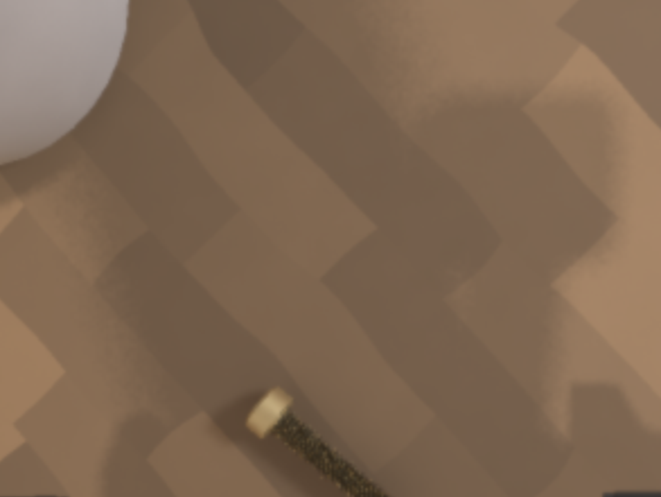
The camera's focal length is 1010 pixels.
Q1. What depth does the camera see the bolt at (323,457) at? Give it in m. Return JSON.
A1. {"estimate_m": 0.186}

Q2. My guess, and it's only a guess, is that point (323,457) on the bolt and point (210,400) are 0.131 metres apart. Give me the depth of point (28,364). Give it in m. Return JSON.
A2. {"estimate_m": 0.206}

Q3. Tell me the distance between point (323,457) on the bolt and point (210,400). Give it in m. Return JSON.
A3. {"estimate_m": 0.026}

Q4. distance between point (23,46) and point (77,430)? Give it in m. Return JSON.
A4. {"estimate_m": 0.082}

